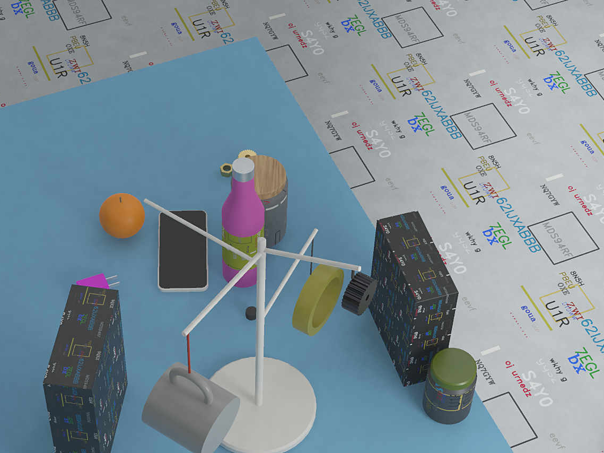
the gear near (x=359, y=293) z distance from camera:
1.72 m.
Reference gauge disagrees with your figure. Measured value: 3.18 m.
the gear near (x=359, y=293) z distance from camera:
3.18 m.
